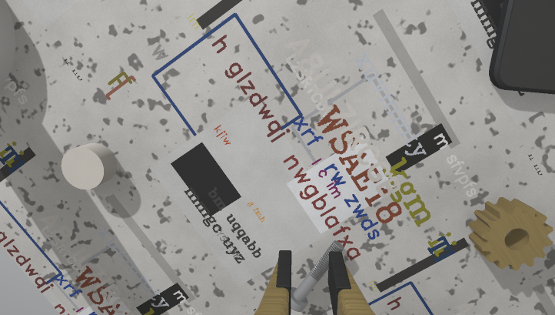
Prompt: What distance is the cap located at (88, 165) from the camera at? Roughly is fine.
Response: approximately 19 centimetres

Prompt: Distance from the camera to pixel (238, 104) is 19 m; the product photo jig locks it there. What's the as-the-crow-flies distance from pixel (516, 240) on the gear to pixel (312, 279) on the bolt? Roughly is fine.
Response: approximately 13 centimetres

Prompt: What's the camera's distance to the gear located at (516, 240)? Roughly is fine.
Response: approximately 19 centimetres

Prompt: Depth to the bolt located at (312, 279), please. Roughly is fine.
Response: approximately 20 centimetres

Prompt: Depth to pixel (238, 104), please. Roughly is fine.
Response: I think there's been a mix-up: it looks like 19 centimetres, not 19 m.

